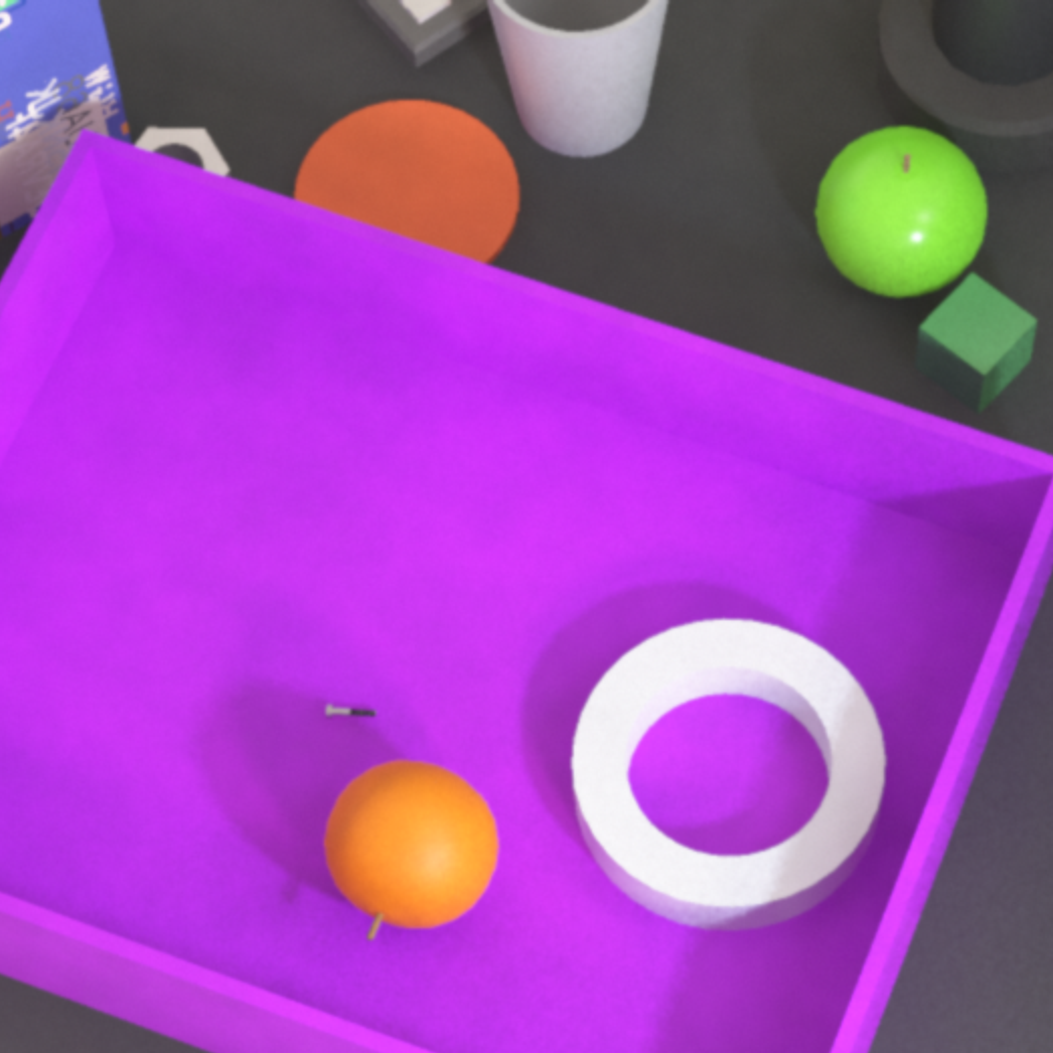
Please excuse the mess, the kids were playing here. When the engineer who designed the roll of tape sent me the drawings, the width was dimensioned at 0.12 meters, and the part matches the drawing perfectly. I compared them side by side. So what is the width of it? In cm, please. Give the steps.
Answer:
Real span = 12.0 cm (given)
No estimate is needed, so the answer is 12.0 cm.
